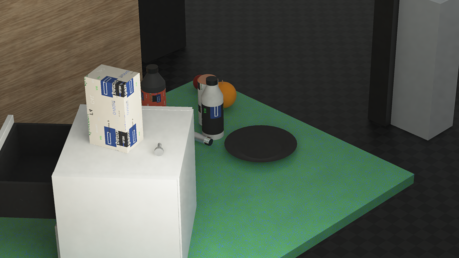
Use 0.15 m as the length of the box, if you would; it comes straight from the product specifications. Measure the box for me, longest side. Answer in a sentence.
The span of the box along its longest direction is 0.15 m.
